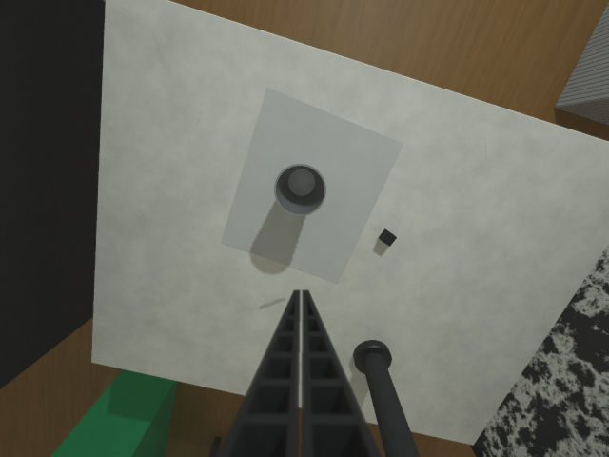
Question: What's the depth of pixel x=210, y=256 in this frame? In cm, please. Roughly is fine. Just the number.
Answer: 56

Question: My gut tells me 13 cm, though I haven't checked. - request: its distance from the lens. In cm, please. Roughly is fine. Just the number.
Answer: 56

